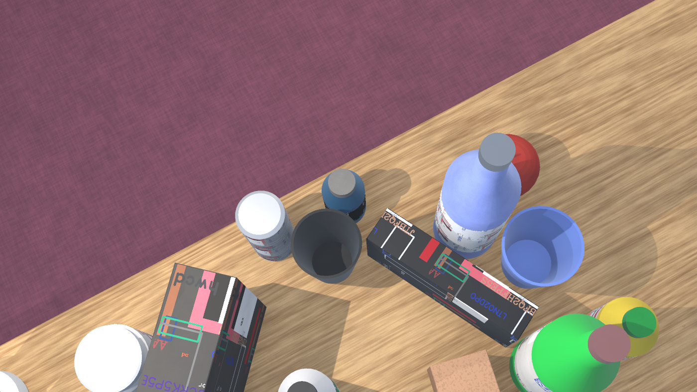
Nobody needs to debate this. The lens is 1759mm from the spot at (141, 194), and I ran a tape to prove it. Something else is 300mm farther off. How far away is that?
2059mm
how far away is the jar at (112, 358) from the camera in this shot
841mm
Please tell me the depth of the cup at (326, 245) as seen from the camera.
1004mm
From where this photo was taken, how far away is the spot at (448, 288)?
893mm
